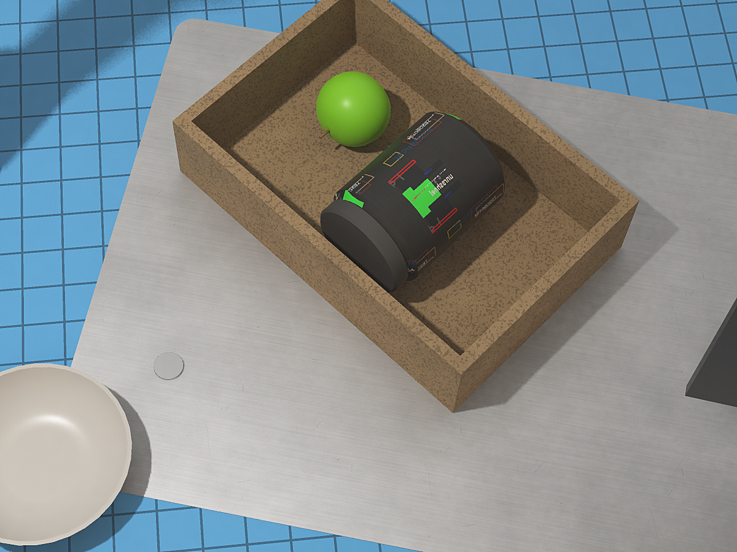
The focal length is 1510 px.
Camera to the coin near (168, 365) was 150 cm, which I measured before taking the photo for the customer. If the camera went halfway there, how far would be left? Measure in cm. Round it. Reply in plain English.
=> That comes to 75 cm.
